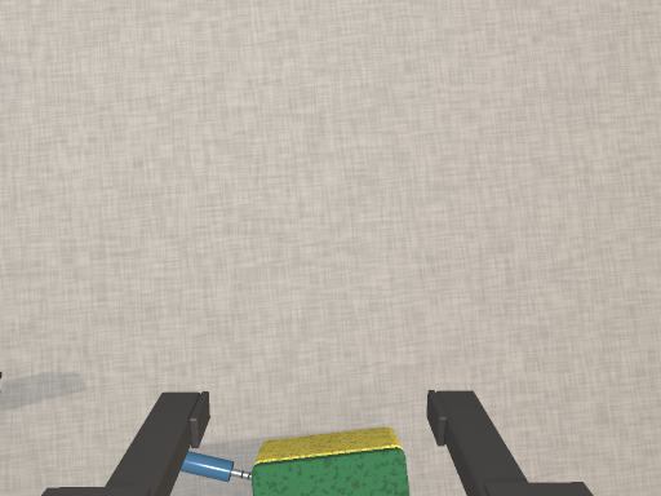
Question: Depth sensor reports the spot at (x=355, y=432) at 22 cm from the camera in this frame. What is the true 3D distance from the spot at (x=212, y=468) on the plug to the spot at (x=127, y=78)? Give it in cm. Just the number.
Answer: 18.5

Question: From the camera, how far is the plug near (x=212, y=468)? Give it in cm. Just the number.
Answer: 21.4

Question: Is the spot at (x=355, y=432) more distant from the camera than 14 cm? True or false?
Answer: true

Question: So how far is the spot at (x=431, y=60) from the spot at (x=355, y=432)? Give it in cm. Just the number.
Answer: 17.9

